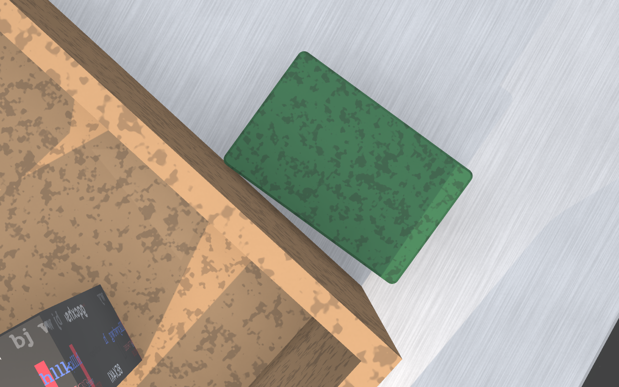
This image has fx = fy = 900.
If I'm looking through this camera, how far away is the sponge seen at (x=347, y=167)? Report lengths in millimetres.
359 mm
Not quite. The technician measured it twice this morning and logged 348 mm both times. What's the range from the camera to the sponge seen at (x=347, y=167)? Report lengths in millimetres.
348 mm
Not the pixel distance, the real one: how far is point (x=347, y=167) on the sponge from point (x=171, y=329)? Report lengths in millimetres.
105 mm
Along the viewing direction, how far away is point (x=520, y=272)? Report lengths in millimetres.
385 mm
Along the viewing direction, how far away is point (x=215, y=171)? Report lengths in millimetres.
274 mm
